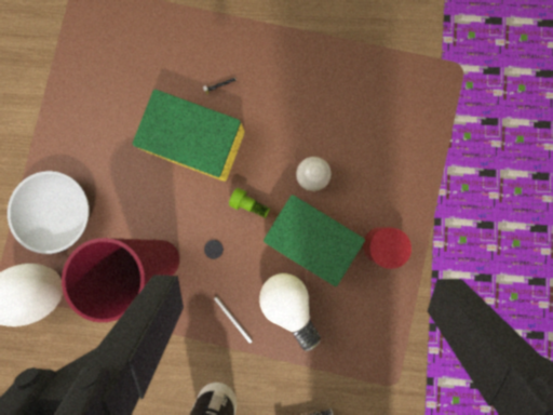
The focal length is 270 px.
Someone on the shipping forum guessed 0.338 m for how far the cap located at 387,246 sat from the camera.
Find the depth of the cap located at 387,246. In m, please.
0.302 m
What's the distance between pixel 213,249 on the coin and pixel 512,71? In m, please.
1.349 m
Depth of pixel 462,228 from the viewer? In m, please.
1.022 m
